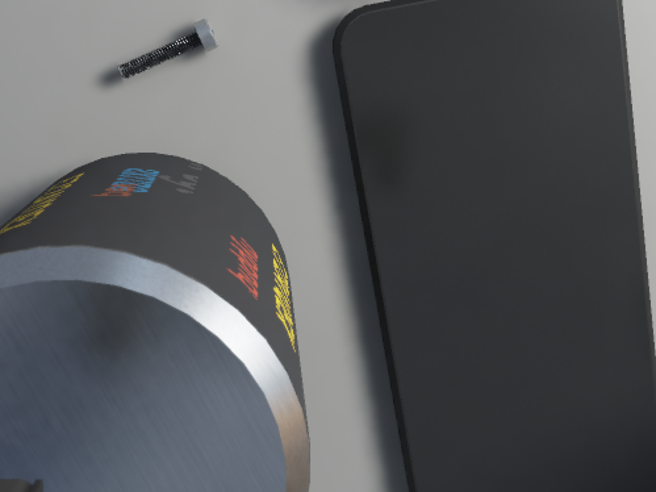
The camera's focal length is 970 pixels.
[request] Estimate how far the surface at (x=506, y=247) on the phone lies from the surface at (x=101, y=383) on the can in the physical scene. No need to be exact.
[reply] 13 cm
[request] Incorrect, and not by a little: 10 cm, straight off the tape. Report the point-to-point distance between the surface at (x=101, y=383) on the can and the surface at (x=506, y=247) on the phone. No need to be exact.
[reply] 10 cm
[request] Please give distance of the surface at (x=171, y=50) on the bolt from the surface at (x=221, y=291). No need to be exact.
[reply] 8 cm
